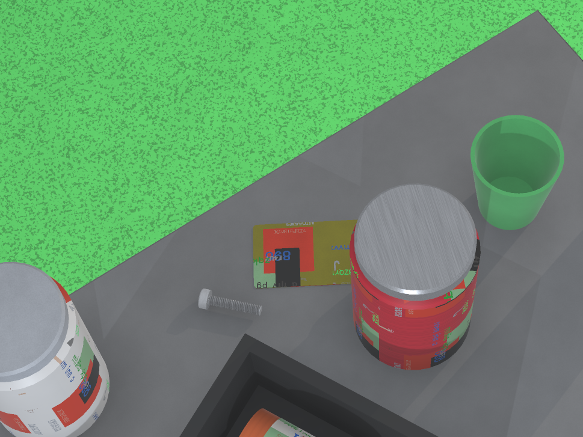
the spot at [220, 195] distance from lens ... 208.3cm
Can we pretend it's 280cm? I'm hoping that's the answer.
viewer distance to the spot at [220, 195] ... 208.3cm
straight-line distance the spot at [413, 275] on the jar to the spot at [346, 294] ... 16.1cm
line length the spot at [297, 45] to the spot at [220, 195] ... 28.1cm
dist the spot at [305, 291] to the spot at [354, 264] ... 13.8cm
